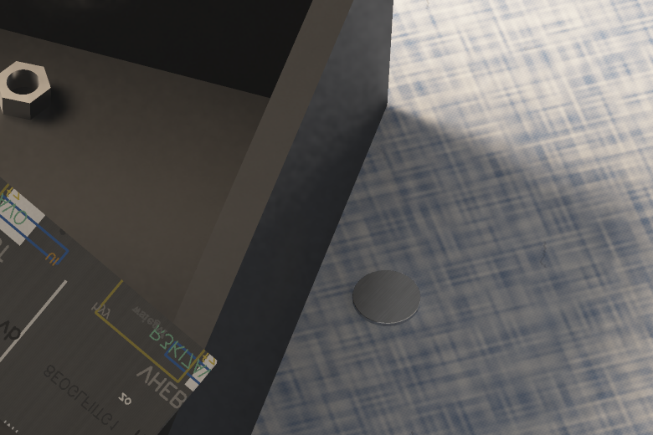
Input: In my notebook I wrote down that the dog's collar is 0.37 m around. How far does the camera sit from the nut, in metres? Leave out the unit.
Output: 1.76
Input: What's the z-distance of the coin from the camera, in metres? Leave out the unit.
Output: 1.7
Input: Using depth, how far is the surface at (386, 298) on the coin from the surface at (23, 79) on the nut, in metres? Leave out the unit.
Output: 0.17
